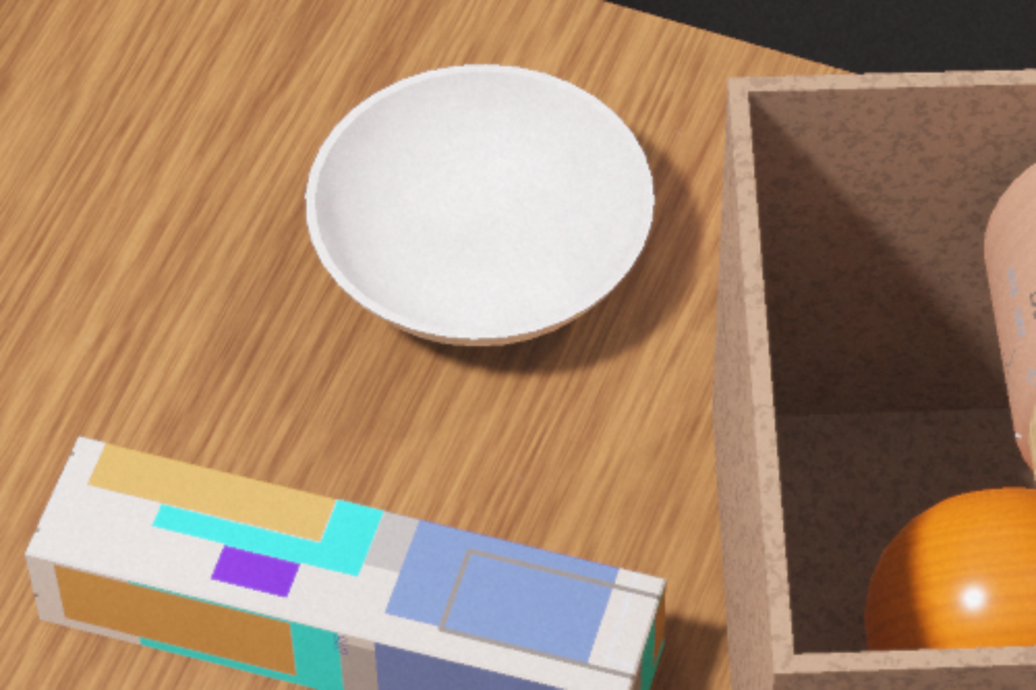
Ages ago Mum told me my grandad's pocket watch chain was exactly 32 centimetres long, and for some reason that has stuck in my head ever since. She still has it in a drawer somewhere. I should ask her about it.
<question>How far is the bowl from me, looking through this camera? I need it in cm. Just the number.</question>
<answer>123</answer>
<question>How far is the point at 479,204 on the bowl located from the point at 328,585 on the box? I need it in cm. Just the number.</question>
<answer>18</answer>
